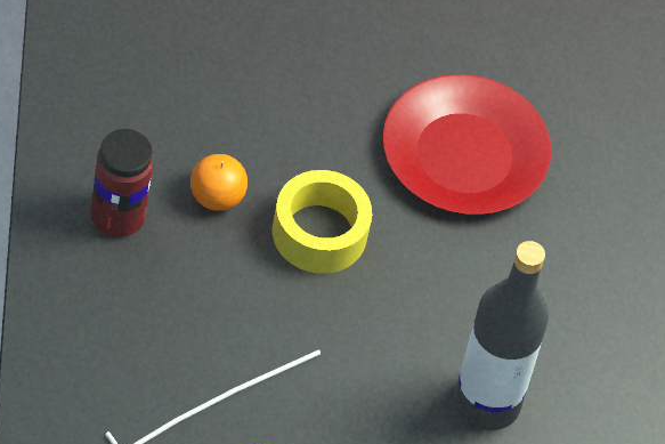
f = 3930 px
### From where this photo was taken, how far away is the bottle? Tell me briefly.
Close to 4.19m.

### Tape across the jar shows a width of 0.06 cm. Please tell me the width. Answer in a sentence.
I think there's been a mix-up: it looks like 0.06m, not 0.06 cm.

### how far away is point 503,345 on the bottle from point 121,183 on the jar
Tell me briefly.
Roughly 0.47m in a straight line.

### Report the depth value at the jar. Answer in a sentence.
It's about 4.33m away.

